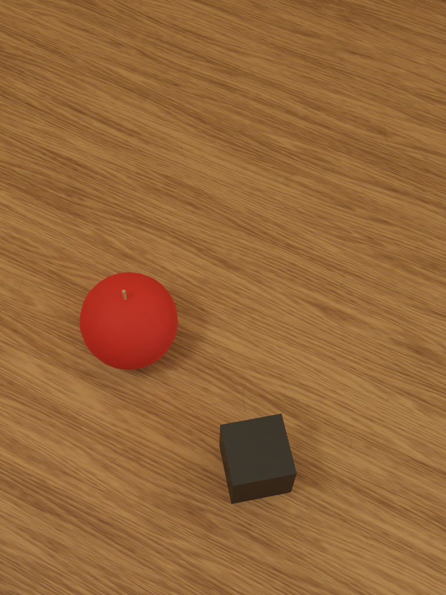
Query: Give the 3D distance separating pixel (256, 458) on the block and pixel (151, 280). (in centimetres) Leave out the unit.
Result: 15.1
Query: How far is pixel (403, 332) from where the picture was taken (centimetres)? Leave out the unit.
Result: 63
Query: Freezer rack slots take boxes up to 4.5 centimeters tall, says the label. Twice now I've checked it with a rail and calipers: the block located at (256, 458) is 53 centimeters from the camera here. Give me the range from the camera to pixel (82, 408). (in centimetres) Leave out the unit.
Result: 59.2
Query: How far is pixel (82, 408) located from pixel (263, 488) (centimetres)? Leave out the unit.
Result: 15
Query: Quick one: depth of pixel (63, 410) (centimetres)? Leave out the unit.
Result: 59.1
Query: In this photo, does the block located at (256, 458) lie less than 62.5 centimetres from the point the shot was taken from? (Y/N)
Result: Y.
